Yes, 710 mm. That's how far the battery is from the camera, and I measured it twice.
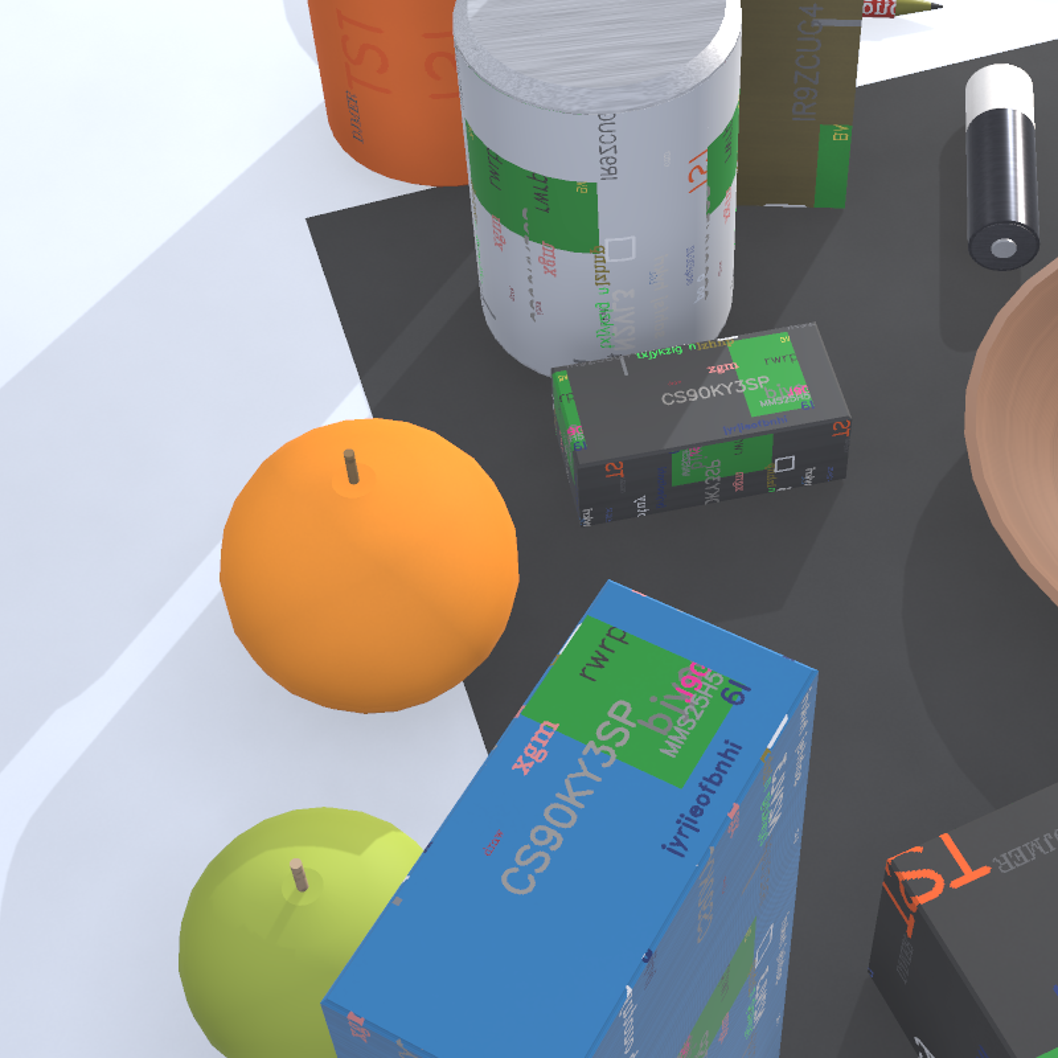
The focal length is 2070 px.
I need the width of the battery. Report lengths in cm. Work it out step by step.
Distance from the camera ≈ 71.0 cm, as given
Opposite edges: (966, 168), (1035, 166)
Span in pixels = sqrt((1035 - 966)^2 + (168 - 166)^2) = 69 px
Physical span = distance from the camera * span in pixels / focal length = 71.0 * 69 / 2070 = 2.4 cm
